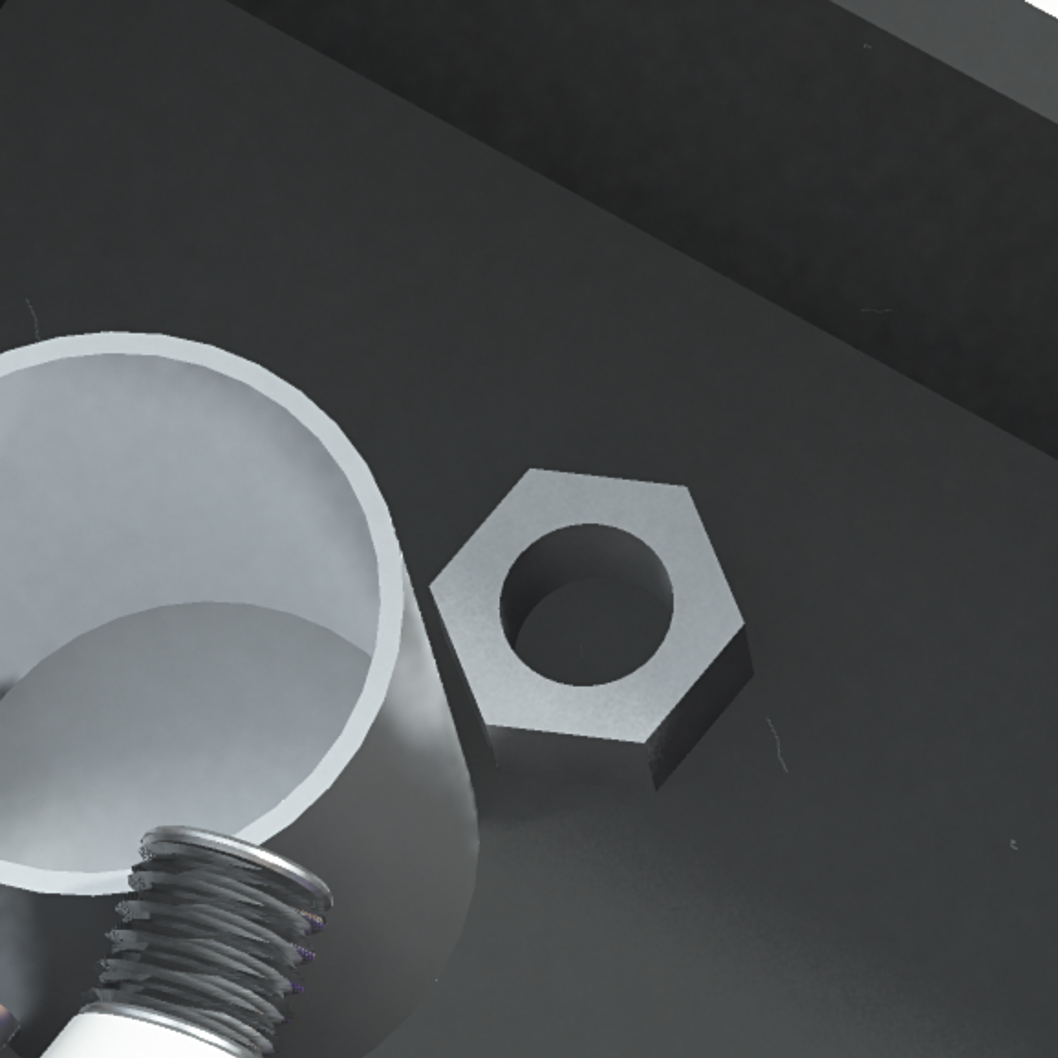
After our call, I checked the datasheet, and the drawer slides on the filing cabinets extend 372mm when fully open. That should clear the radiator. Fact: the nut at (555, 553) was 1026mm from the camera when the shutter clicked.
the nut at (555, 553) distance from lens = 1026mm
